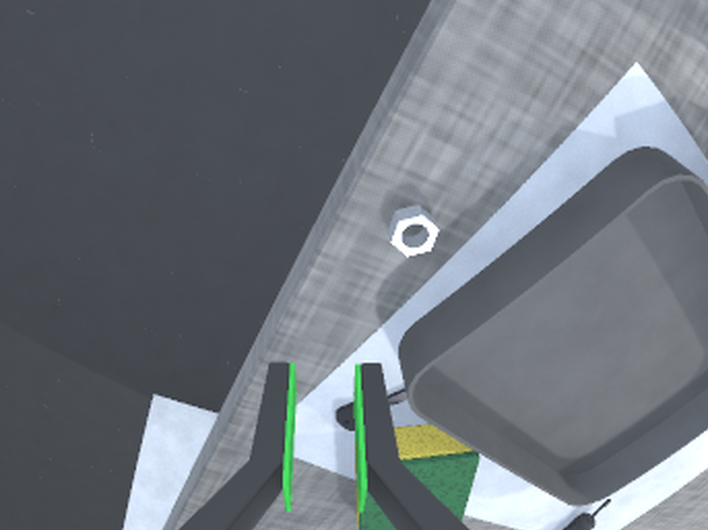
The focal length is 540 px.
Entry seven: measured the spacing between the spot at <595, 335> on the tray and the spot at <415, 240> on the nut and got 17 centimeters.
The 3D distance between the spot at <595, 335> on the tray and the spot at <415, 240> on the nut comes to 17 centimeters.
